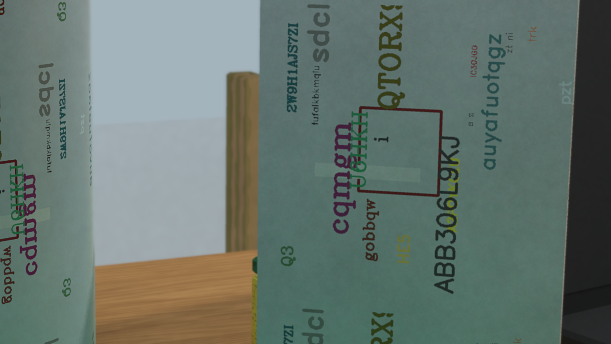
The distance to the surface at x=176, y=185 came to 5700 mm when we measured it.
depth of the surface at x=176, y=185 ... 5700 mm
